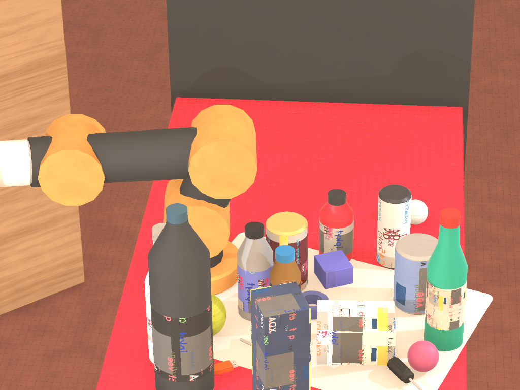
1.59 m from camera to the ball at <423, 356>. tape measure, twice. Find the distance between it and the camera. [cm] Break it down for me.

Depth ≈ 159.0 cm (given)
So the depth is 159.0 cm.
